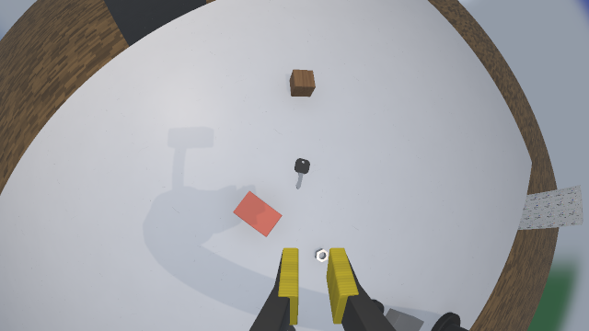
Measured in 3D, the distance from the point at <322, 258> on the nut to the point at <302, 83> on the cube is 248 mm.
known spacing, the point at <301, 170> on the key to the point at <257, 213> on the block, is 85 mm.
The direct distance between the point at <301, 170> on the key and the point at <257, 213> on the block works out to 85 mm.
